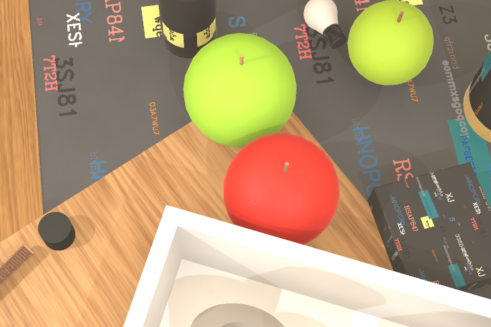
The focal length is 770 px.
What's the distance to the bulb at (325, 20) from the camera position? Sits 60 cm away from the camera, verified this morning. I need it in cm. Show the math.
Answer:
Distance from the camera ~ 60.0 cm (as stated)
Answer: 60.0 cm
